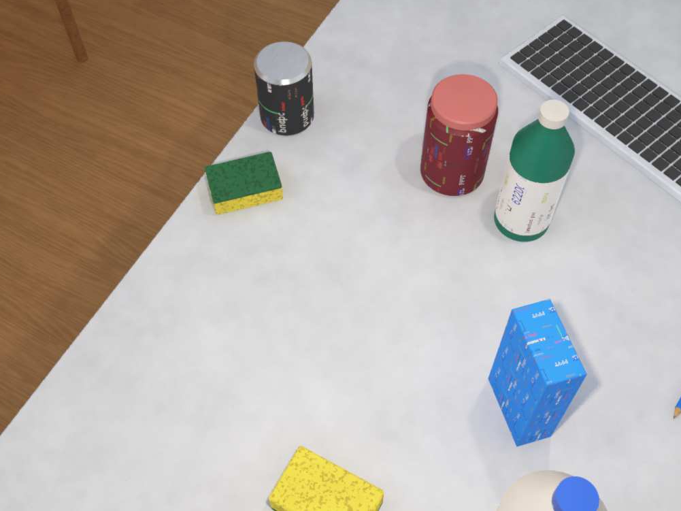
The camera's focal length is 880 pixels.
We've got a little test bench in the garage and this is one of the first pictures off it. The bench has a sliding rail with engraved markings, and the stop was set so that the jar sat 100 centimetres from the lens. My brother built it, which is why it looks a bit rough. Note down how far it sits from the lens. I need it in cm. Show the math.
Depth ~ 100.0 cm (your figure)
Answer: 100.0 cm
